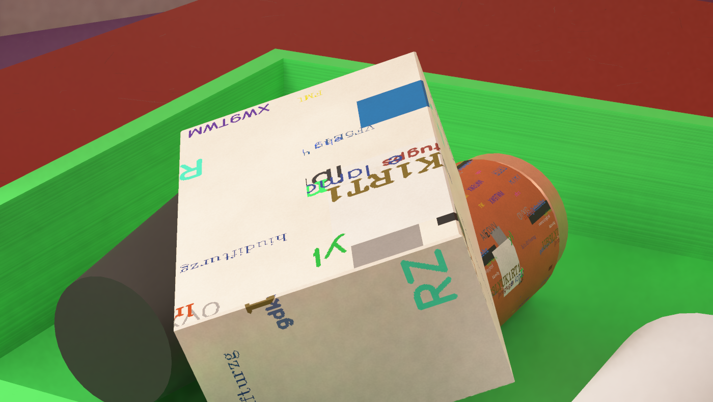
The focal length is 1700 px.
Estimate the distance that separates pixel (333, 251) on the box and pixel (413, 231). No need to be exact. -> about 3cm
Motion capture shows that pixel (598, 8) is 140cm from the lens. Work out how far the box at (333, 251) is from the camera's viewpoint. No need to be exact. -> about 61cm
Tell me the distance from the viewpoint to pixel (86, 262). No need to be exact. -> about 87cm
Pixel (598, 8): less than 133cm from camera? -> no
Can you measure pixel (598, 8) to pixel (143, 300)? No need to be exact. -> about 76cm
